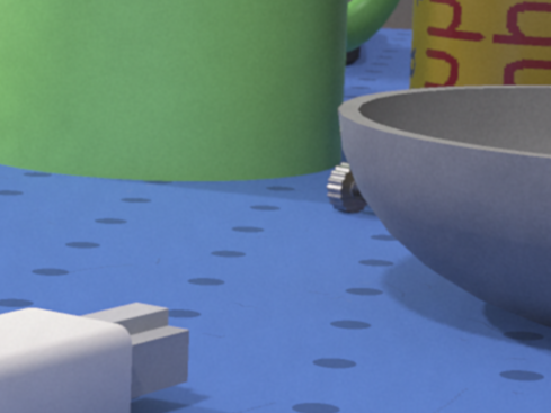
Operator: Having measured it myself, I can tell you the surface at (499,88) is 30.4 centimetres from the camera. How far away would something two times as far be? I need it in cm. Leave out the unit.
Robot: 60.8
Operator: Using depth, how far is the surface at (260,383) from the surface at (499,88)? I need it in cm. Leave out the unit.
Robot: 8.7
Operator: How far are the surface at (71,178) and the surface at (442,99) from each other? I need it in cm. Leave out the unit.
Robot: 8.9
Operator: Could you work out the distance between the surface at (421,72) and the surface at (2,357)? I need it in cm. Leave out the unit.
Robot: 16
